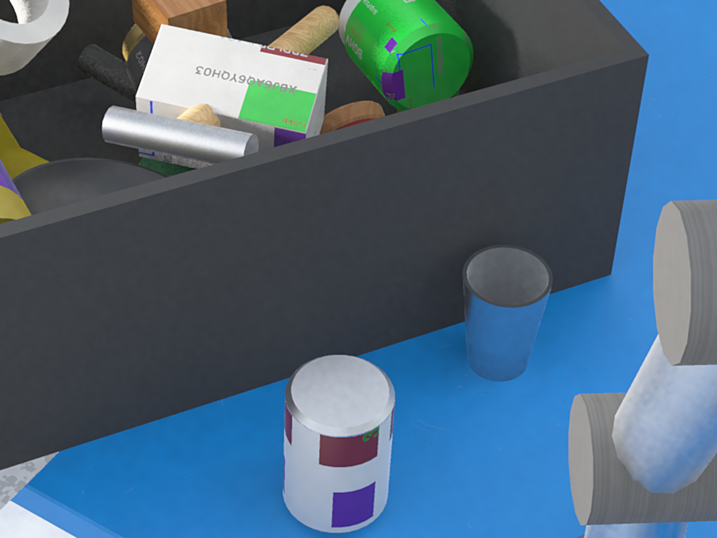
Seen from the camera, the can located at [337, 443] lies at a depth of 4.5 ft.
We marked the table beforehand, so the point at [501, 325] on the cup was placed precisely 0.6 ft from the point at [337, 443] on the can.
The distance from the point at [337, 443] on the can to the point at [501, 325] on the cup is 0.6 ft.
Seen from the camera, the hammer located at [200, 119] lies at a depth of 4.7 ft.
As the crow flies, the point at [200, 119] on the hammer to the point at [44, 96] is 1.1 ft.
